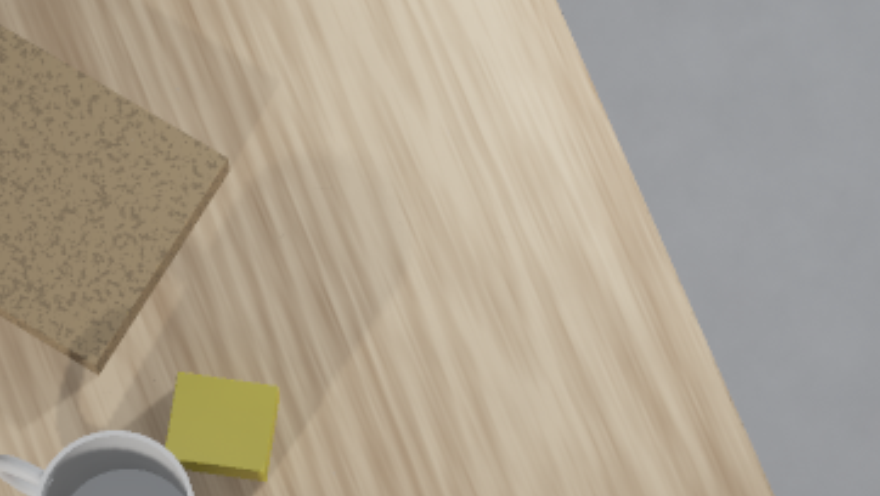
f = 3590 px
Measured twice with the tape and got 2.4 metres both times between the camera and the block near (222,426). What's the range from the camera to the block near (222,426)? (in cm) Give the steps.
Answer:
Depth = 240.0 cm, as given
Answer: 240.0 cm
